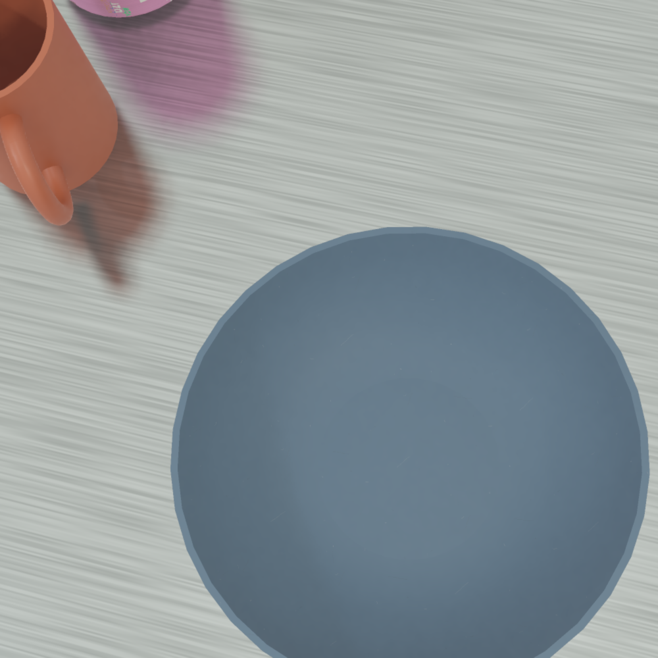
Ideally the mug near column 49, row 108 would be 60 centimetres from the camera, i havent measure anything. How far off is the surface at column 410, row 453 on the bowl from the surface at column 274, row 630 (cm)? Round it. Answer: 10 centimetres
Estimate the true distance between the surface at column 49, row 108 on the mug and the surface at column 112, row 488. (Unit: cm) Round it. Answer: 17 centimetres
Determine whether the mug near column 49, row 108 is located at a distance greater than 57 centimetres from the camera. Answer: no
